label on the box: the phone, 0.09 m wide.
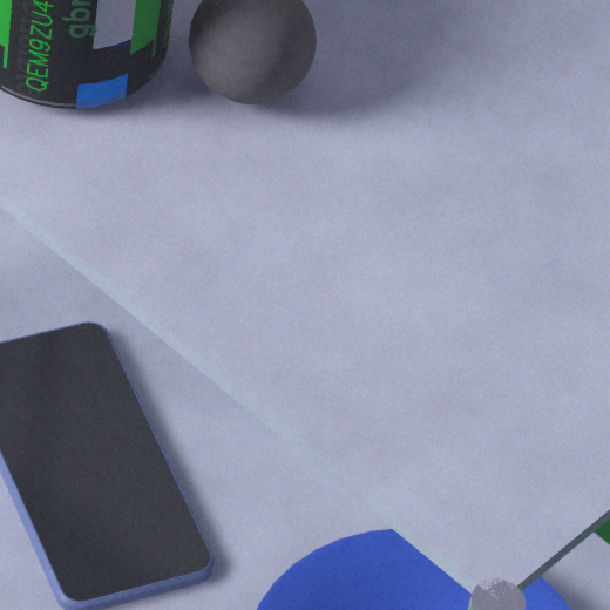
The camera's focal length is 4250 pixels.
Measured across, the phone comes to 0.09 m.
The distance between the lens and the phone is 2.31 m.
